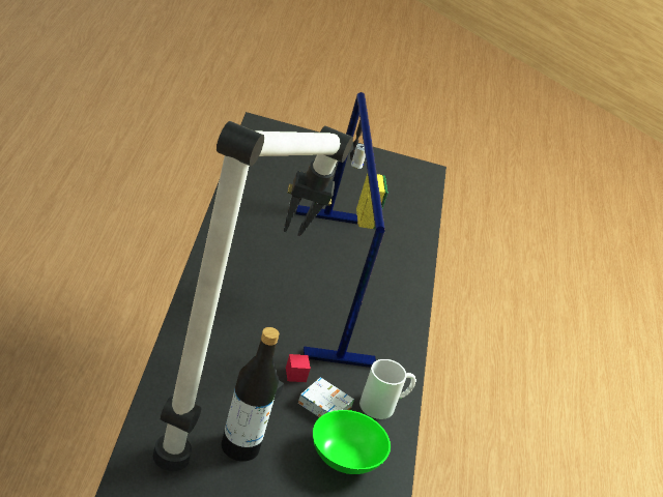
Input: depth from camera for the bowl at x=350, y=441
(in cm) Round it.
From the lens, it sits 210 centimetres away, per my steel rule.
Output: No need to estimate: it's 210 centimetres.
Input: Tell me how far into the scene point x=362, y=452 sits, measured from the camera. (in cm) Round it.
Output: The camera is 209 centimetres from point x=362, y=452.
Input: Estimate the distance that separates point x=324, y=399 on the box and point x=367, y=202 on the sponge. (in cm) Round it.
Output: Straight line: 37 centimetres.
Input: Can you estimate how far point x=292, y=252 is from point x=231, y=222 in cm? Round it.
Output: Straight line: 82 centimetres.
